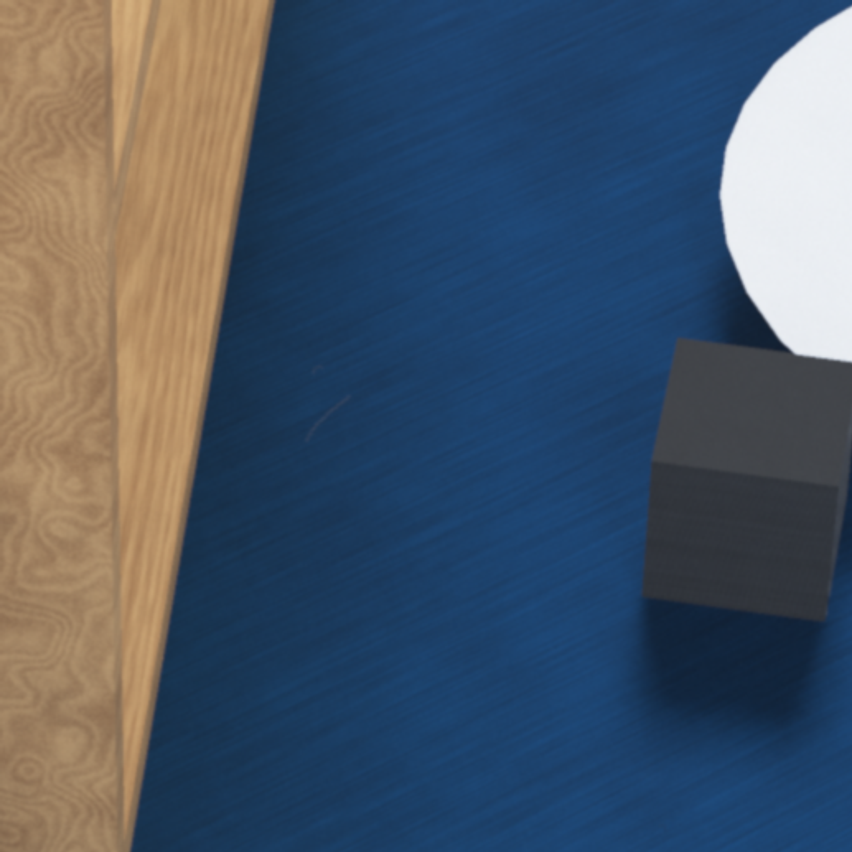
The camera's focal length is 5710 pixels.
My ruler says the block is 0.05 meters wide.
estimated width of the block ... 0.05 meters
